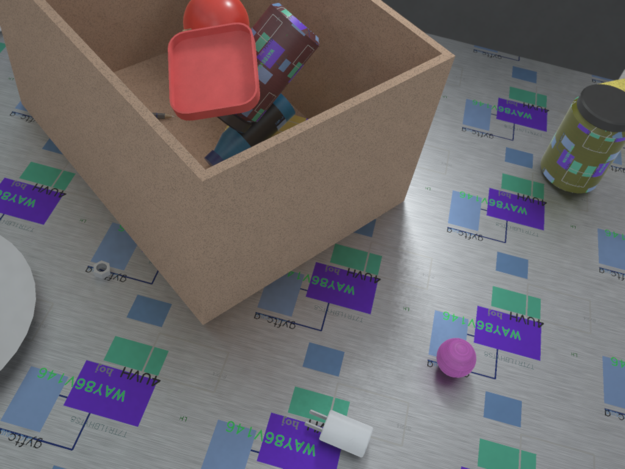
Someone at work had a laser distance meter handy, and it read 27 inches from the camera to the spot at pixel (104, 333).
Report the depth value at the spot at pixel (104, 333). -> 27 inches
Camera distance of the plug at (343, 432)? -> 24.6 inches
